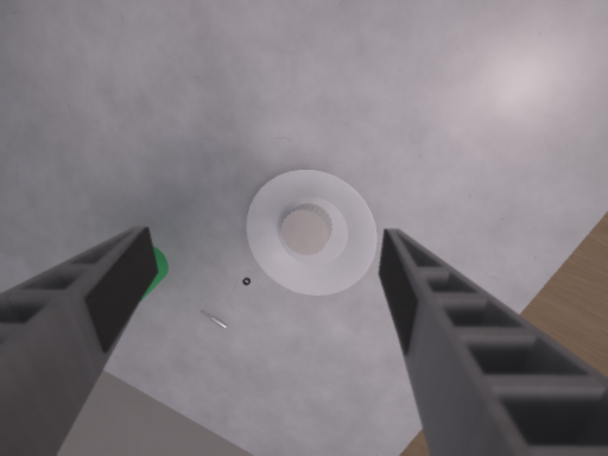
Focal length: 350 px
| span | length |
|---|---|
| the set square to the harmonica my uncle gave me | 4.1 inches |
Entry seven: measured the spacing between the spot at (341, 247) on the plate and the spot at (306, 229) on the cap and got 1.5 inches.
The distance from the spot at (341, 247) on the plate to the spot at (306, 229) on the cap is 1.5 inches.
